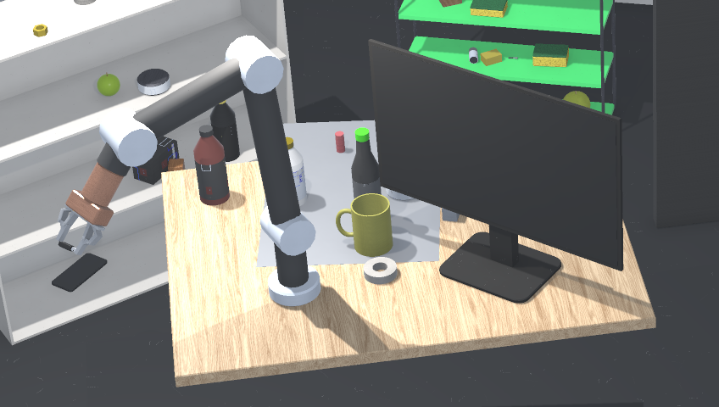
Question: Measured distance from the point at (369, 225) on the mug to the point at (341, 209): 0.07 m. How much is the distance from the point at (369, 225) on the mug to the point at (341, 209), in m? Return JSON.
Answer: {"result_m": 0.07}

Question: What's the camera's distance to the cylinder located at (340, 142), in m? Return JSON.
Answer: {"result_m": 4.77}

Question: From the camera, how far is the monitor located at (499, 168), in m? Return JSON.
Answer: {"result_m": 4.3}

